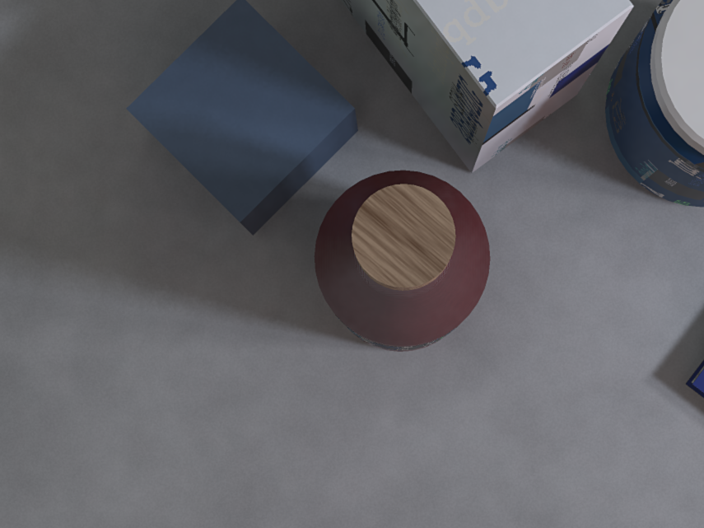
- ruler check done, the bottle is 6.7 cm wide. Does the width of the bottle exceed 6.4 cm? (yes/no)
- Yes.
